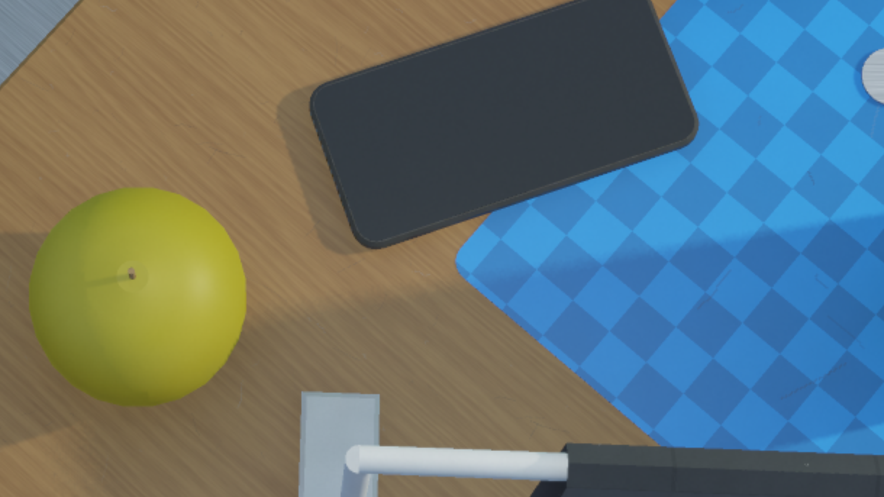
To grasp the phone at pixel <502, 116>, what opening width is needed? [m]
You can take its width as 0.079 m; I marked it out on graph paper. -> 0.079 m
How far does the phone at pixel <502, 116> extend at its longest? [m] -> 0.166 m
